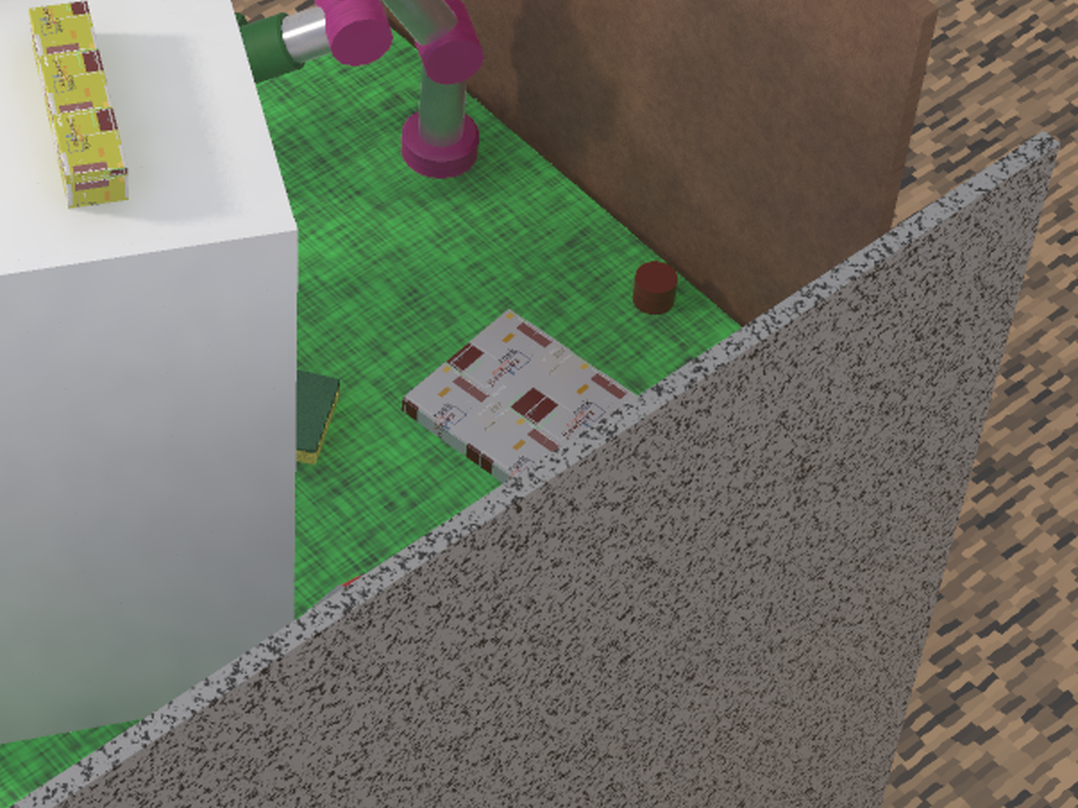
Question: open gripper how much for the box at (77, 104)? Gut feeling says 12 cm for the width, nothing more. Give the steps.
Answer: Distance ~ 252.0 cm
Edge pixels: (46, 111), (109, 97)
Size in pixels = sqrt((109 - 46)**2 + (111 - 97)**2) = 65 px
Focal length ~ 3110 px
Physical size = distance * size in pixels / focal length = 252.0 * 65 / 3110 = 5.3 cm
